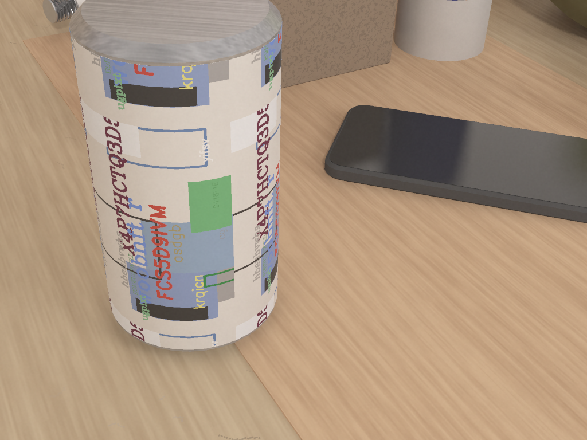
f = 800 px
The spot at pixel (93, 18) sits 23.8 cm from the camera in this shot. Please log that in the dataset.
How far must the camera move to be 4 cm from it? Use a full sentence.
It works out to 19.8 cm.
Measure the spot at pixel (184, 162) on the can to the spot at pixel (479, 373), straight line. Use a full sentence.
A string stretched from the spot at pixel (184, 162) on the can to the spot at pixel (479, 373) would measure 13.4 cm.
